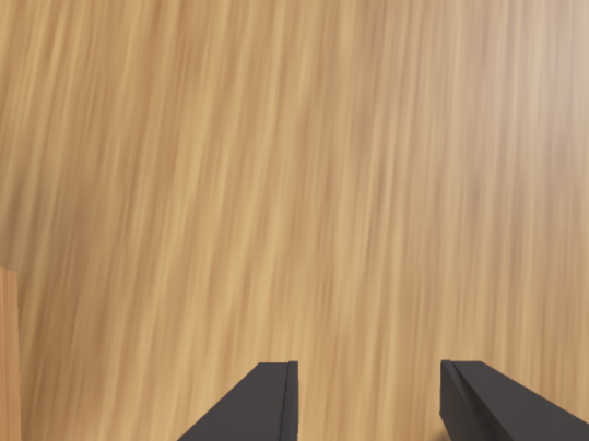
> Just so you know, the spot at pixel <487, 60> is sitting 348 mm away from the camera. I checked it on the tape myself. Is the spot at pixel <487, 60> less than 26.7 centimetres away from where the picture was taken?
No
